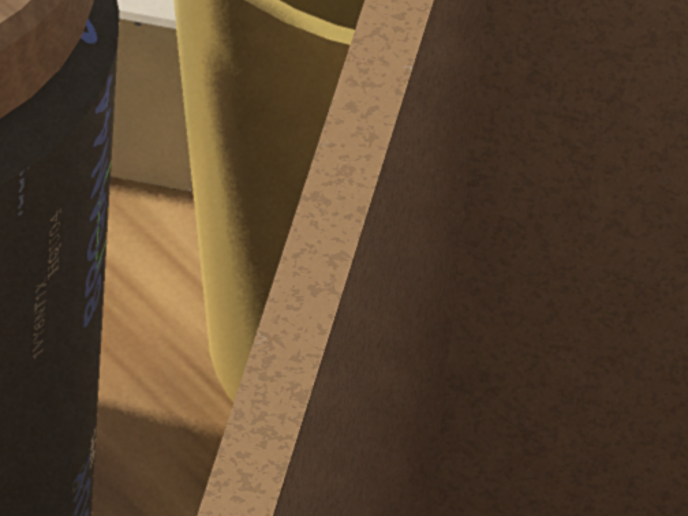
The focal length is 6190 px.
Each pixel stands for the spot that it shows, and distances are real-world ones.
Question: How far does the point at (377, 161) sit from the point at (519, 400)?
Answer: 125 mm.

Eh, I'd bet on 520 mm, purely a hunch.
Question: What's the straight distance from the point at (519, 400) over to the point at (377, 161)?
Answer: 125 mm.

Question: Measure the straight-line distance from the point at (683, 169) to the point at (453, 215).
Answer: 28 mm.

